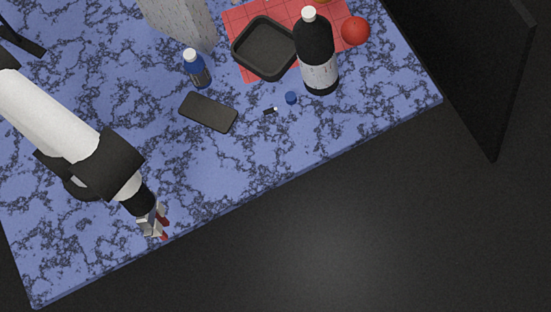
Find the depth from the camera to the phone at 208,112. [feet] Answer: 6.6 feet
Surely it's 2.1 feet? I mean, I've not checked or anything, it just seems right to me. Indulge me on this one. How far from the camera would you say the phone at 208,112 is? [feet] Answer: 6.6 feet
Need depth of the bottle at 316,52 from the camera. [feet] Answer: 5.9 feet
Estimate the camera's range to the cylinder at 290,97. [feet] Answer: 6.5 feet
